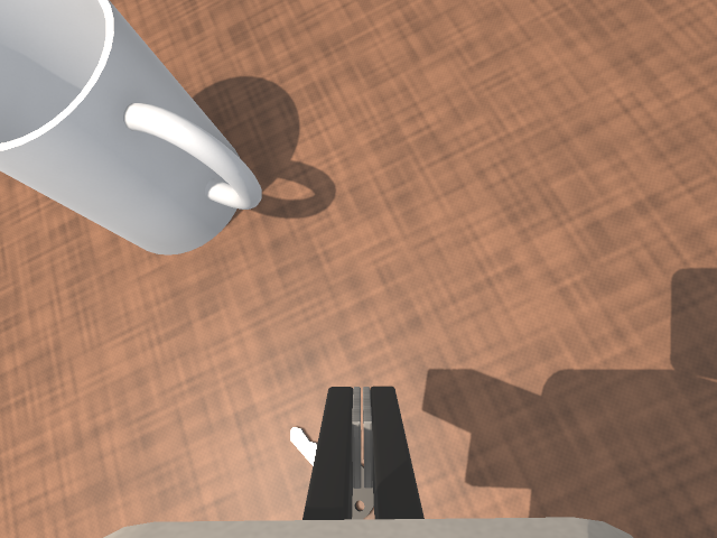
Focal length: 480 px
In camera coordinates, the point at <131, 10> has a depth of 315 millimetres.
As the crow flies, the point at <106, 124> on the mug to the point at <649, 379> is 221 millimetres.
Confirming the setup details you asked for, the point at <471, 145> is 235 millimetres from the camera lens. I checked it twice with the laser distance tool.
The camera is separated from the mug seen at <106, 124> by 167 millimetres.
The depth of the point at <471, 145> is 235 millimetres.
